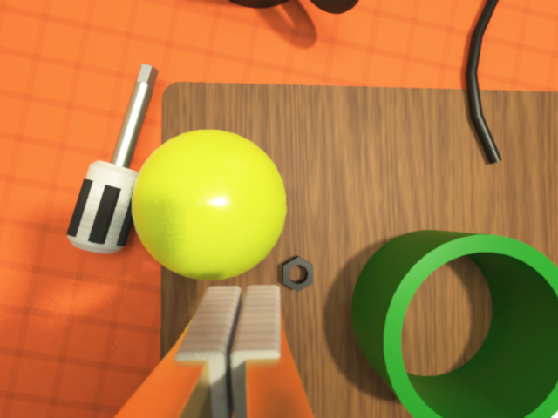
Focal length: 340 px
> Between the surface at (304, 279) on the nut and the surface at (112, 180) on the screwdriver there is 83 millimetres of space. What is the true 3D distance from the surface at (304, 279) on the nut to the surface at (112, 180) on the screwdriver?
Straight line: 83 millimetres.
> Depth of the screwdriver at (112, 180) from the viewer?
It's 122 millimetres away.
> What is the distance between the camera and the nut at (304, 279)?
Depth: 141 millimetres.
